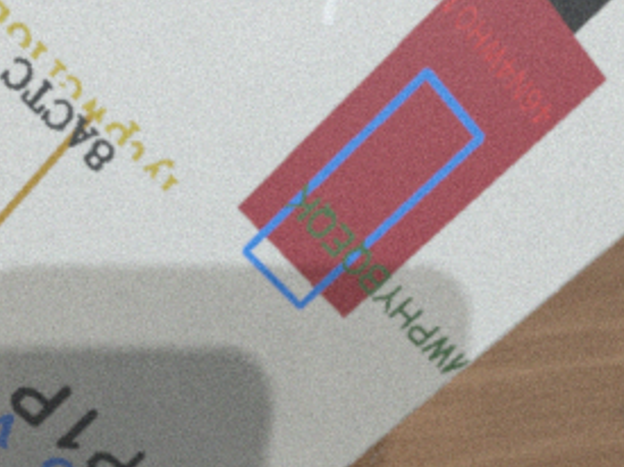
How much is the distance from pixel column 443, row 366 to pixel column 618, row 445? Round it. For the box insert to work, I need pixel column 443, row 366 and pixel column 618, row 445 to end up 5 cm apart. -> 6 cm
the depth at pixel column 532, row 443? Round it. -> 11 cm
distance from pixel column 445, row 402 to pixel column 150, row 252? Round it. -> 7 cm
